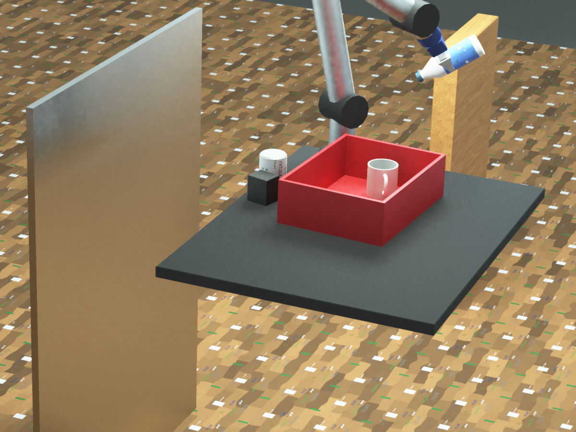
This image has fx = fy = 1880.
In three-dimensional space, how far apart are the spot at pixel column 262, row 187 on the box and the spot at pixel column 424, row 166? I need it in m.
0.45 m
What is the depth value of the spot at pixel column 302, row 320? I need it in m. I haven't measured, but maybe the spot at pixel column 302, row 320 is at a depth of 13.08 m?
6.51 m
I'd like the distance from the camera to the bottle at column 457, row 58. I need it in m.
5.38 m
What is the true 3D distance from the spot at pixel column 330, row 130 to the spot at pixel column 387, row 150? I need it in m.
0.21 m
